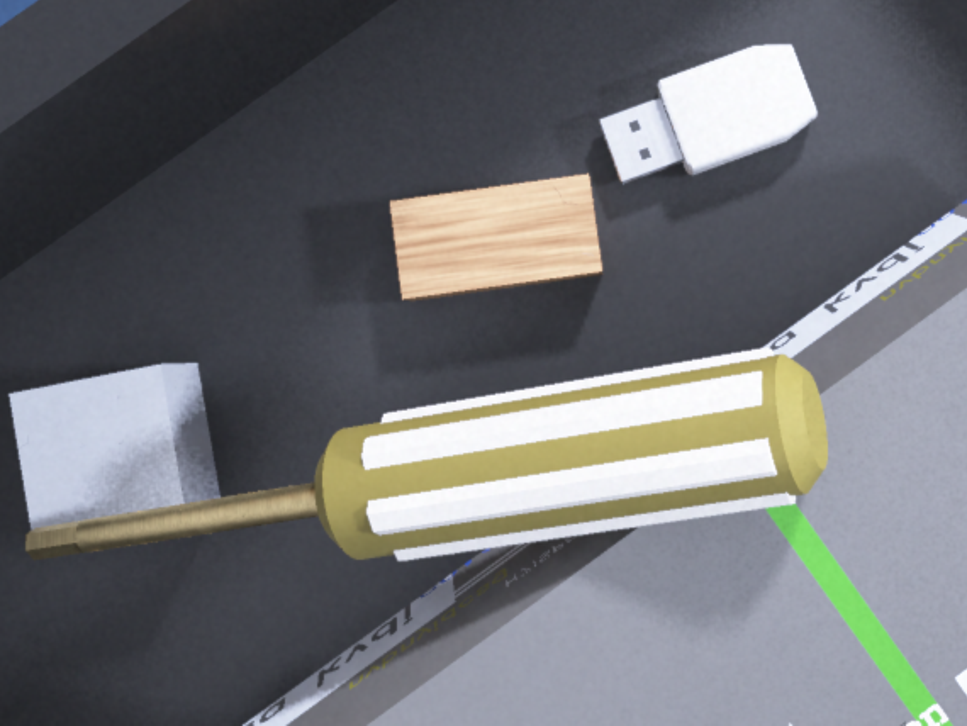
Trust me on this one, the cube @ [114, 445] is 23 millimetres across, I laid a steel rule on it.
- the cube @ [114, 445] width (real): 23 millimetres
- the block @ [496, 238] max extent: 35 millimetres
